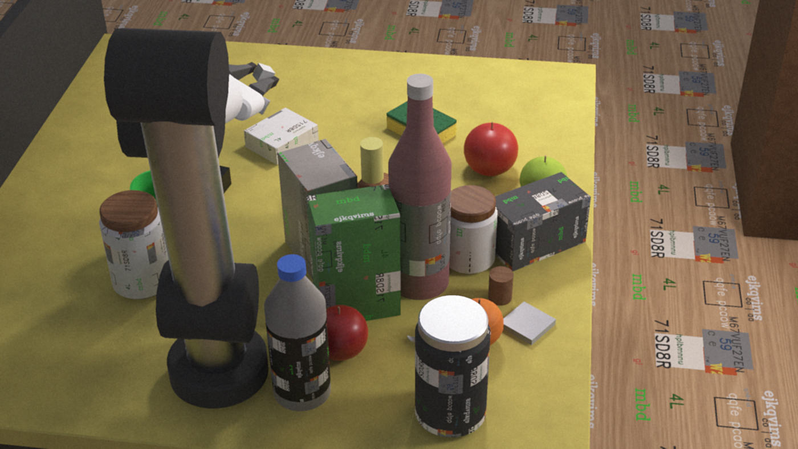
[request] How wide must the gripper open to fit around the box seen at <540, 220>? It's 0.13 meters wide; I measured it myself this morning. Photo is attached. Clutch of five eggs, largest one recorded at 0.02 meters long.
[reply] 0.13 meters
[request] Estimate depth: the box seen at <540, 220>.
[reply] 1.48 meters
